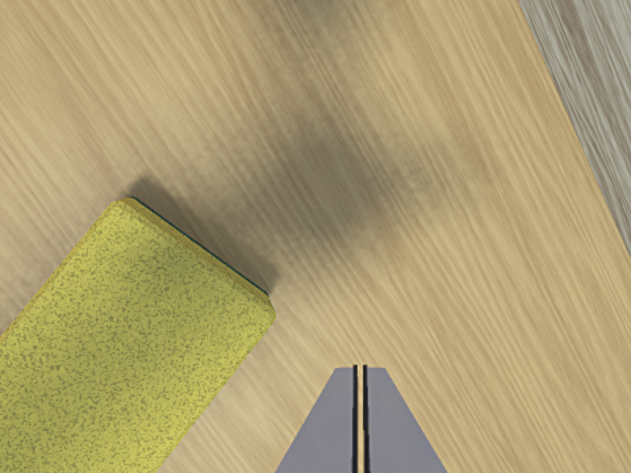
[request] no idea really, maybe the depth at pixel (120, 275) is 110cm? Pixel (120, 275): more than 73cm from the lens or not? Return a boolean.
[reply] false
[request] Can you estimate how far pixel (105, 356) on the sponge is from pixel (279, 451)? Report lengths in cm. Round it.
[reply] Around 10cm.
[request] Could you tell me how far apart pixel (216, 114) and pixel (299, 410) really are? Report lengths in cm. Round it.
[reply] About 14cm, straight-line.
